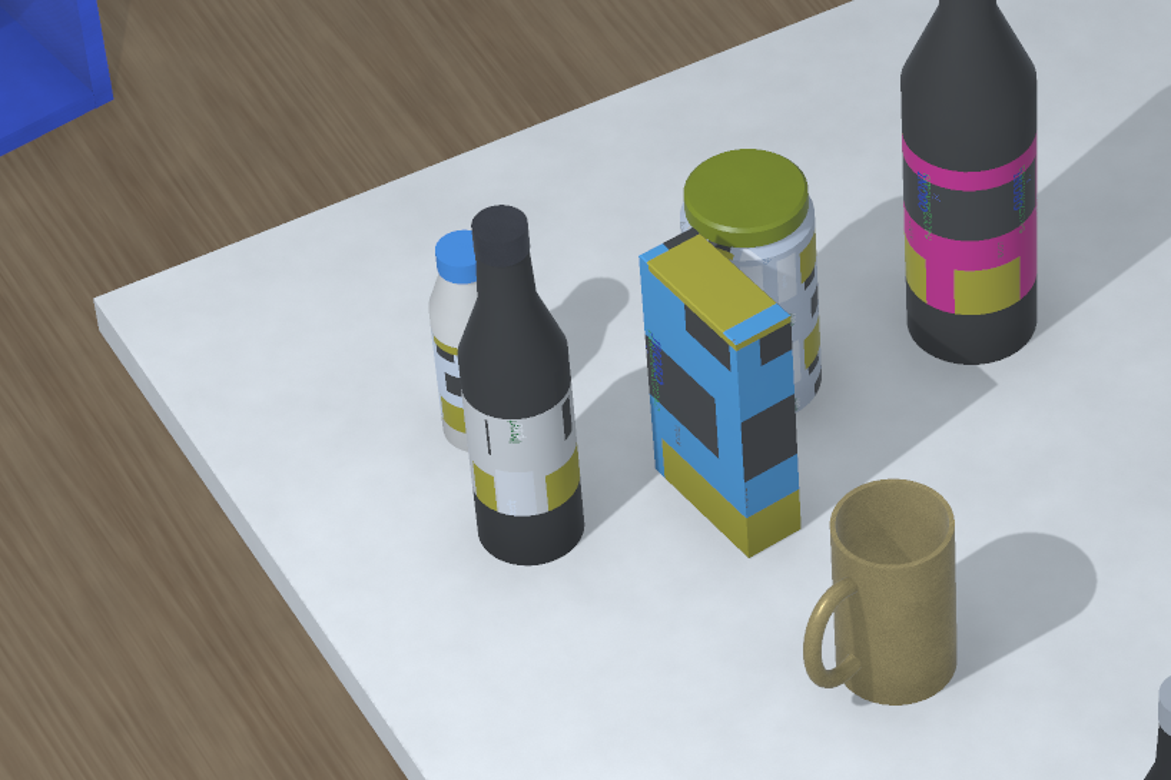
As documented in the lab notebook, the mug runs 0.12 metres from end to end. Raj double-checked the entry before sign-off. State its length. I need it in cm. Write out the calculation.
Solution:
True size = 12.0 cm (given)
There's nothing to calculate: the length is 12.0 cm.
